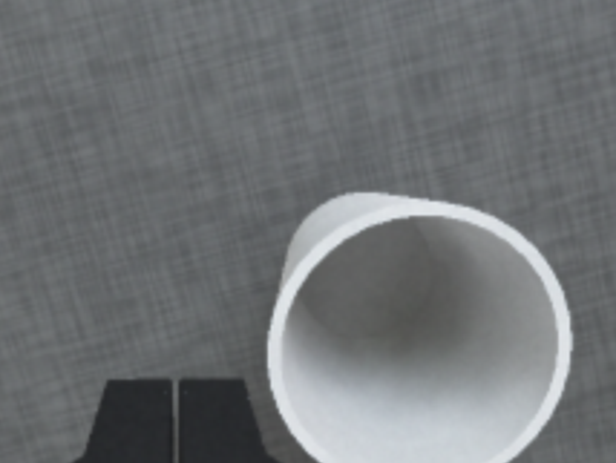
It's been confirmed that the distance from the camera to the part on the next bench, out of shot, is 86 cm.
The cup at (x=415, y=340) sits 34.2 cm from the camera.
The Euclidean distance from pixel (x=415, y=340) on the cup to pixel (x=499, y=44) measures 9.6 cm.
